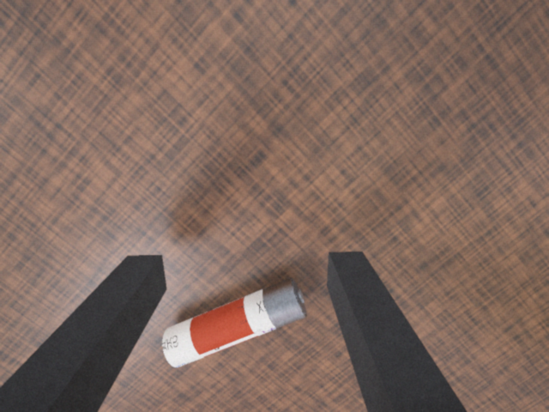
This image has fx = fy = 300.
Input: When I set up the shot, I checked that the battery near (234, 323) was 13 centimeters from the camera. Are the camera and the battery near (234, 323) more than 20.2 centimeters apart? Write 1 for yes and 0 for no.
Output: 0
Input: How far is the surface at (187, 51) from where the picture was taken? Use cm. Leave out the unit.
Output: 11.6
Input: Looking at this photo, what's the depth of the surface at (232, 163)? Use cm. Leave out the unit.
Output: 12.8
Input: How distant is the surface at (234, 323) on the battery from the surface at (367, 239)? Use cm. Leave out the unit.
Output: 7.1
